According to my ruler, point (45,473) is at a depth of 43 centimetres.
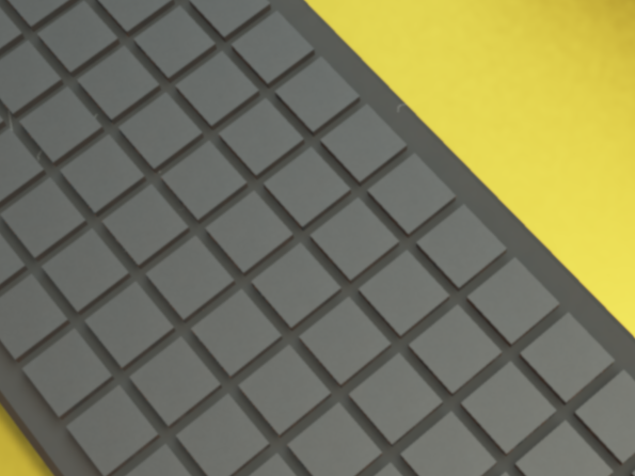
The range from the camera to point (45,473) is 43 centimetres.
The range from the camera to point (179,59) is 46 centimetres.
